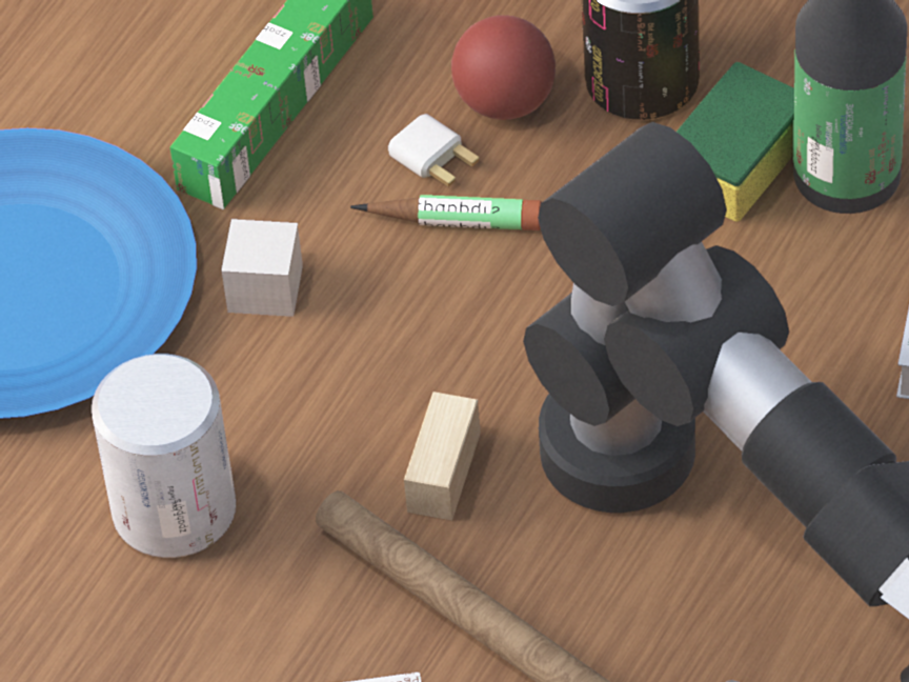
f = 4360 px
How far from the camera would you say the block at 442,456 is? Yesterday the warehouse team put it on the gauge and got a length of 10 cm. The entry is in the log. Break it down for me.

True span ≈ 10.0 cm (your figure)
Endpoints: (423, 514), (461, 397)
Apparent span = √((461 - 423)² + (514 - 397)²) = 123 px
Depth = focal length · true span / apparent span = 4360 · 10.0 / 123 = 354.5 cm
